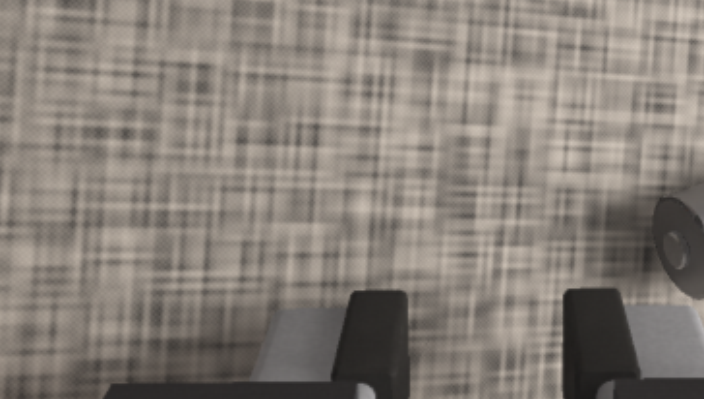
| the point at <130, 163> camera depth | 0.129m |
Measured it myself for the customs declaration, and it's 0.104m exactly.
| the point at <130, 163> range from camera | 0.104m |
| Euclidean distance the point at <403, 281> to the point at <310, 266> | 0.01m |
